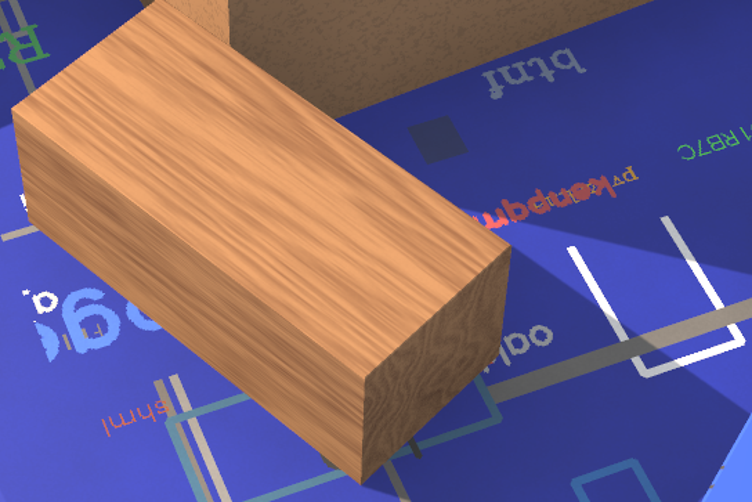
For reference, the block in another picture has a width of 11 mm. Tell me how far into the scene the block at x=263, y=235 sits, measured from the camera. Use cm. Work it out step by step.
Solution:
Physical size ≈ 7.5 cm
Endpoints: (172, 335), (340, 124)
Apparent size = √((340 - 172)² + (335 - 124)²) = 270 px
Focal length ≈ 2270 px
Depth = focal length · physical size / apparent size = 2270 · 7.5 / 270 = 63.1 cm
